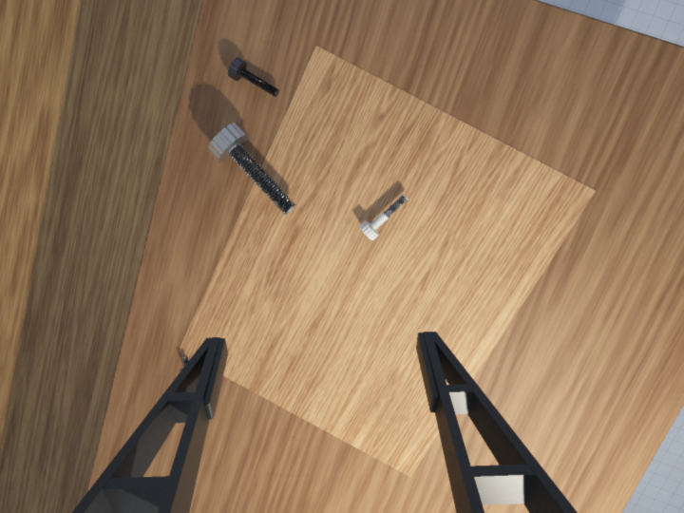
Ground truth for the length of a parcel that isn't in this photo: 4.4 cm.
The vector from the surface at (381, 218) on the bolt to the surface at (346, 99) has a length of 11.4 cm.
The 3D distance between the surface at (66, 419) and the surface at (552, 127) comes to 111.2 cm.
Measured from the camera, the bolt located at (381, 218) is 43.7 cm away.
